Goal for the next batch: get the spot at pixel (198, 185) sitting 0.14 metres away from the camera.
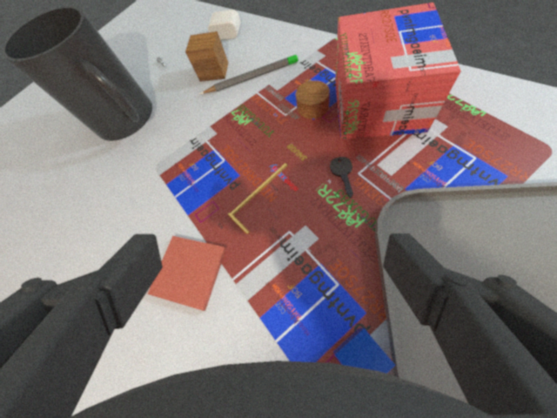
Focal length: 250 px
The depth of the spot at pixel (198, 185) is 0.271 metres.
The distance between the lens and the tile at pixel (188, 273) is 0.225 metres.
